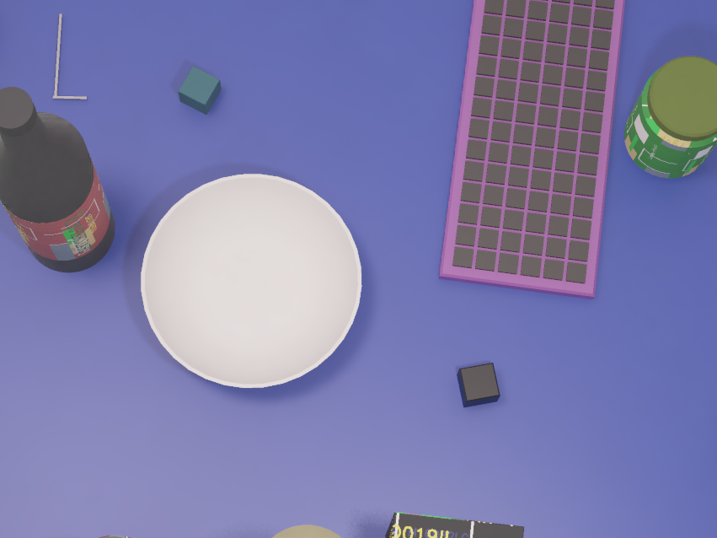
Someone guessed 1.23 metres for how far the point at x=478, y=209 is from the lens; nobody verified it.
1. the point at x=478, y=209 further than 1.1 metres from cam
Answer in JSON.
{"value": true}
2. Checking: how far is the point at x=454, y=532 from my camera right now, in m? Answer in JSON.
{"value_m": 1.25}
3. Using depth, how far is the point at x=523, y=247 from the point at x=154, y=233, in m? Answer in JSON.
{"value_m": 0.31}
